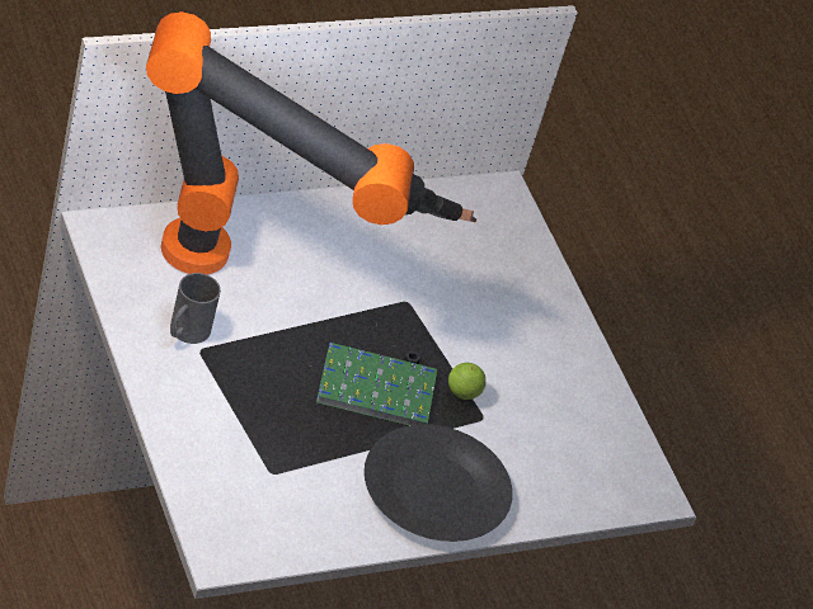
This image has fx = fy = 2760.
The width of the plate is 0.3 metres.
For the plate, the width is 0.3 metres.
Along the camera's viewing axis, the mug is 5.62 metres out.
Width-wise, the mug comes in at 0.08 metres.
